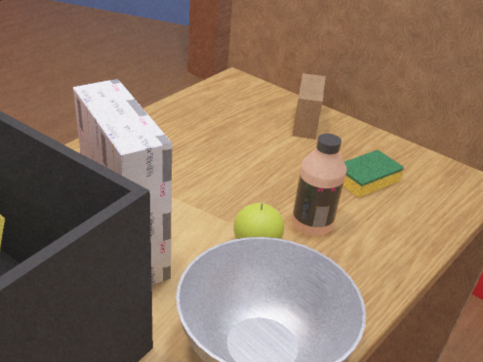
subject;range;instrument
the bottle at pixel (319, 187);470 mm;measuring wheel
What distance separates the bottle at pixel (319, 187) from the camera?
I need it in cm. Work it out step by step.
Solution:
Depth ≈ 47.0 cm (your figure)
Answer: 47.0 cm
